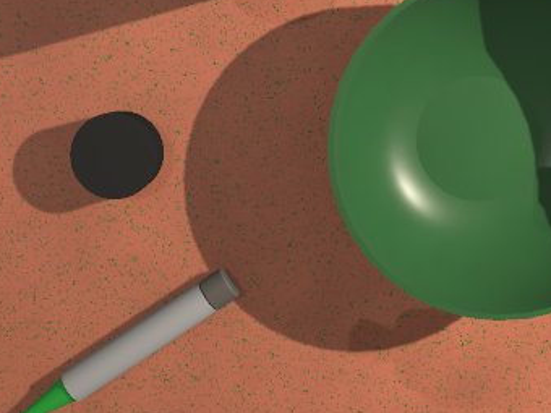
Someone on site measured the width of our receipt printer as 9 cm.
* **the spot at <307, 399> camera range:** 48 cm
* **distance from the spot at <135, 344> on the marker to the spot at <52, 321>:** 5 cm
